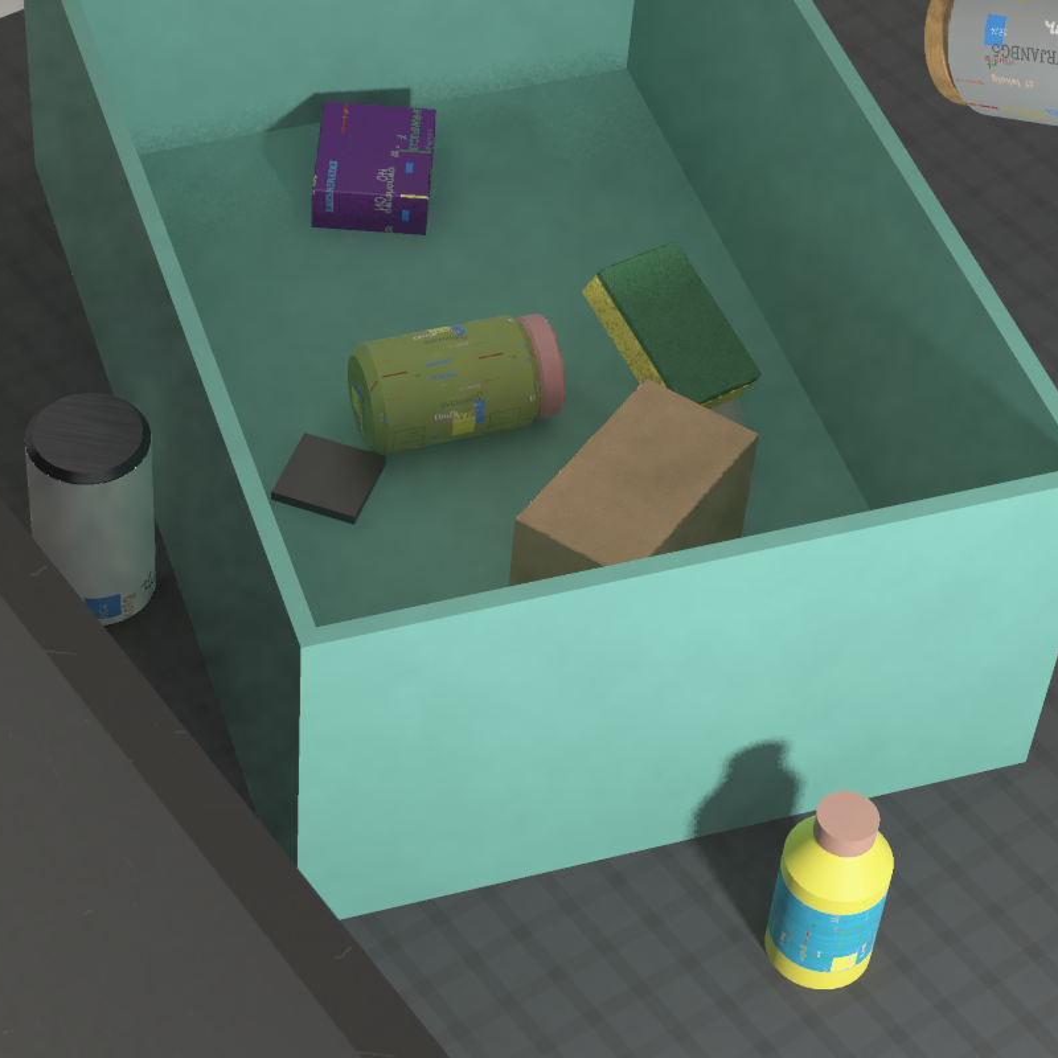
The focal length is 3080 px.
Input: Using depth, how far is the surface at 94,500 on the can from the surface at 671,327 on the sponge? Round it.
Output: 35cm
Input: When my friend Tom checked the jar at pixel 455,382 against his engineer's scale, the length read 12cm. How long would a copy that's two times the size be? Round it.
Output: 24cm
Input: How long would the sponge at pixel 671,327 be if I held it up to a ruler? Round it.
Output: 10cm
